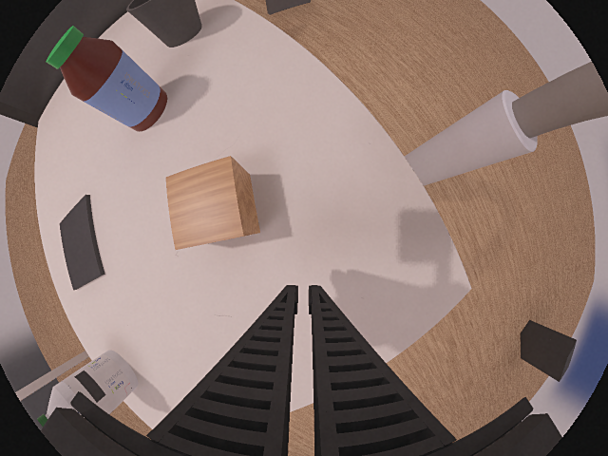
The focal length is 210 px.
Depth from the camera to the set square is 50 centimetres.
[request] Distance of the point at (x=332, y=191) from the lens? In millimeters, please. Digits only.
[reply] 151
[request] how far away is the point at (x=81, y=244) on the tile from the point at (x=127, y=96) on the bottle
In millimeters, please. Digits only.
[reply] 180
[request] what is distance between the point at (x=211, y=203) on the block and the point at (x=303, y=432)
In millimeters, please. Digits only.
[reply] 1503
